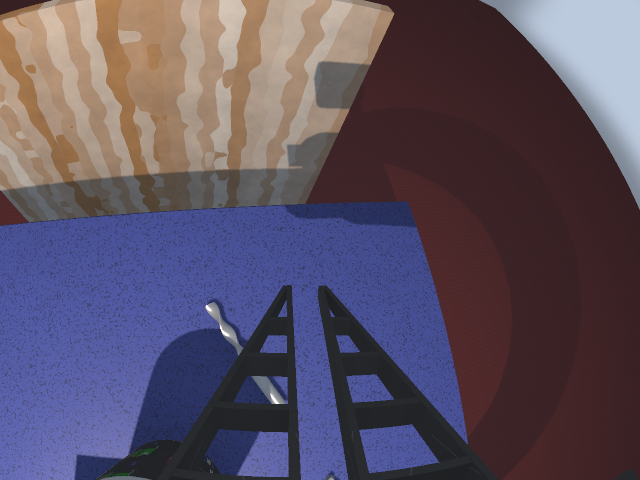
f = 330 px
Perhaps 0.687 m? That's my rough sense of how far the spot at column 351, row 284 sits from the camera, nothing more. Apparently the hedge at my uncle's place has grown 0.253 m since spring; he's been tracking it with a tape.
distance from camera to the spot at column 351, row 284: 0.277 m
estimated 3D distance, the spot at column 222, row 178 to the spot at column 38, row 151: 0.327 m
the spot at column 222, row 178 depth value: 0.56 m
